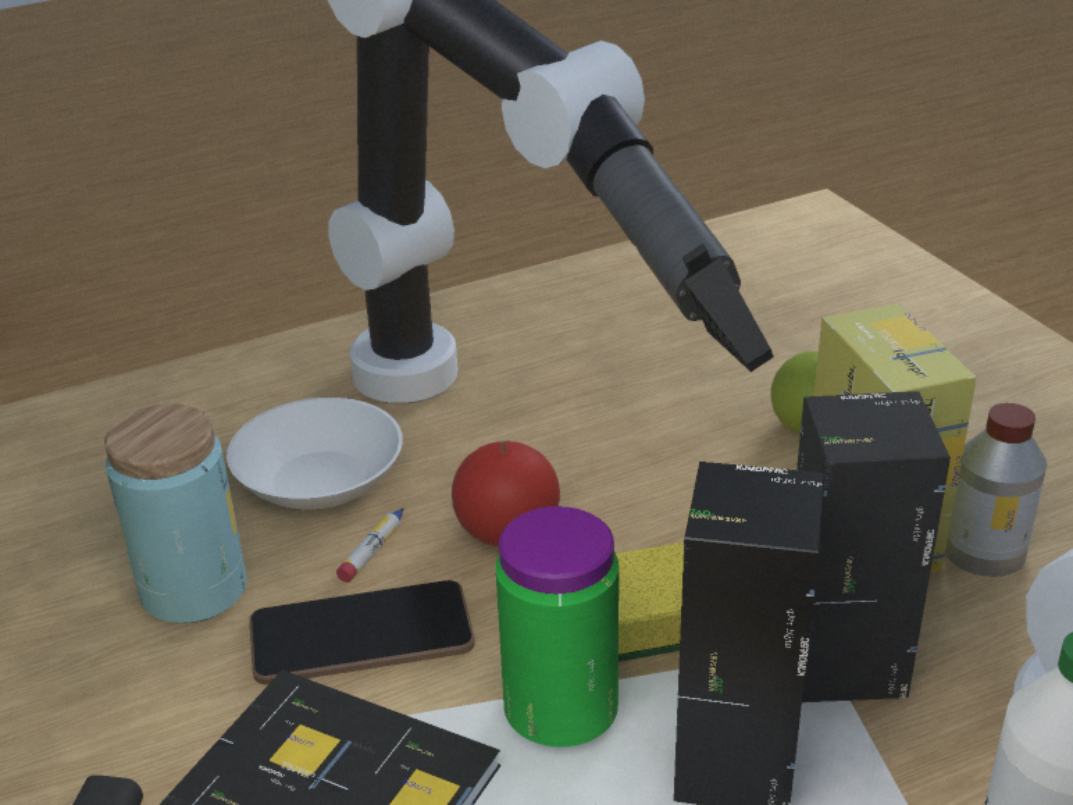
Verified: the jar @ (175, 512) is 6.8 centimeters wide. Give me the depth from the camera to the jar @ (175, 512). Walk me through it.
Physical size = 6.8 cm (as stated)
Opposite edges: (121, 527), (231, 499)
Size in pixels = √((231 - 121)² + (527 - 499)²) = 114 px
Focal length ≈ 1430 px
Distance = focal length · physical size / size in pixels = 1430 · 6.8 / 114 = 85.3 cm
